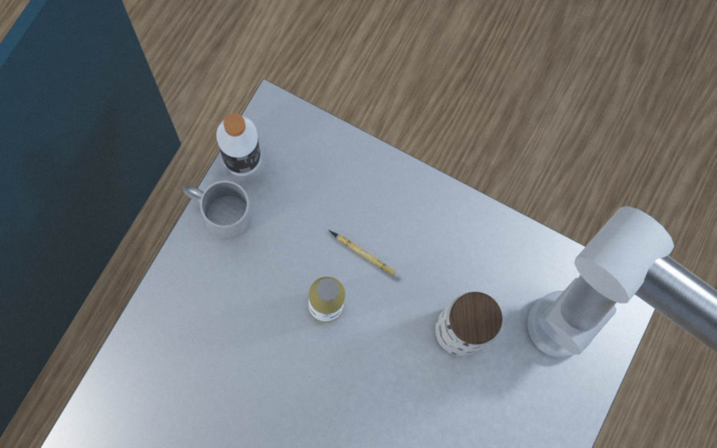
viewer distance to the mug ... 1.44 m.
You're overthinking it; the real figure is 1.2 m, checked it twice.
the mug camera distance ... 1.2 m.
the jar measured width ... 0.06 m.
